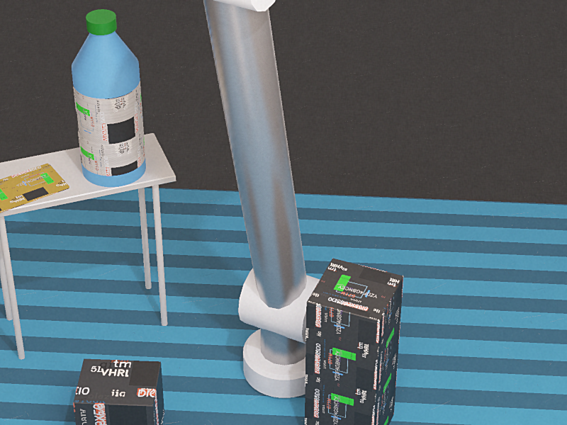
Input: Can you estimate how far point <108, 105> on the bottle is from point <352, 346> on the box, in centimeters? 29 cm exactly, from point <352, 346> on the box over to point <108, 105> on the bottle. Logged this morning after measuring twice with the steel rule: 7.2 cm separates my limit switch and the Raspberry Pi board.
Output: 29 cm
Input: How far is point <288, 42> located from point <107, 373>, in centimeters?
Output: 209.4 cm
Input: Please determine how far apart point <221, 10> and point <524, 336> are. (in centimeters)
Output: 53.5 cm
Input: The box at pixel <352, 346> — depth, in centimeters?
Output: 116.8 cm
